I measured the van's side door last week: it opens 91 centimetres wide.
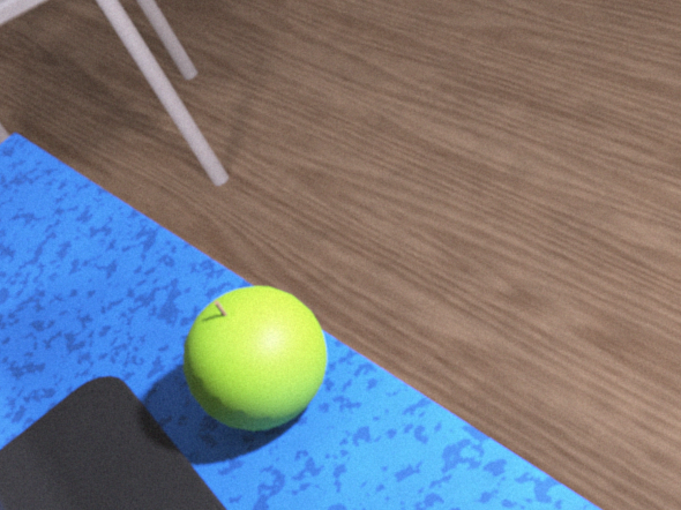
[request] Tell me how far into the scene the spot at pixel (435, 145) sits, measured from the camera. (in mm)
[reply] About 1879 millimeters.
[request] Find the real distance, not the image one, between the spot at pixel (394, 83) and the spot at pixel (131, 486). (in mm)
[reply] About 1460 millimeters.
